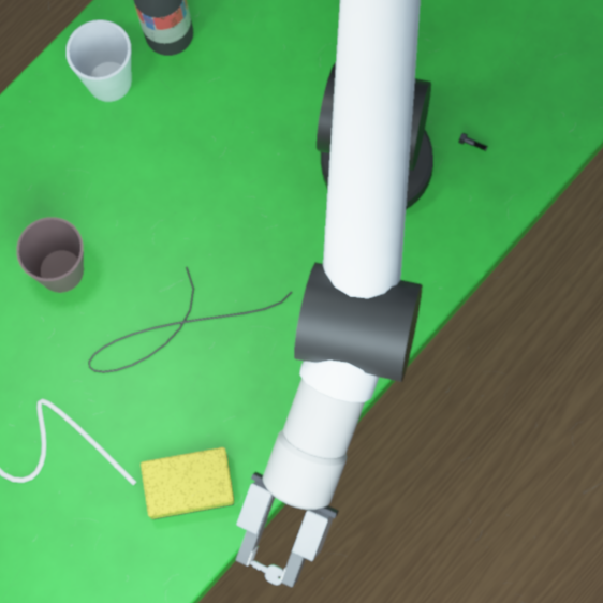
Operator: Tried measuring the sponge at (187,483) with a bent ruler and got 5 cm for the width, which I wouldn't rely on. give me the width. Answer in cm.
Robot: 6
